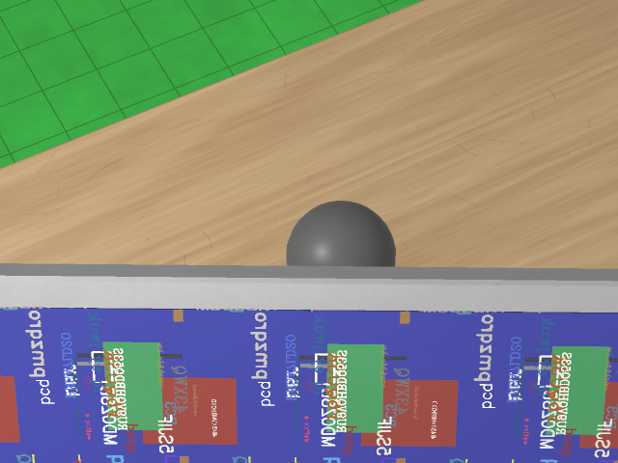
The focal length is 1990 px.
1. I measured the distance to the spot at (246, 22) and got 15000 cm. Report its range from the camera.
15000 cm can't be right. It looks like about 195.3 cm.
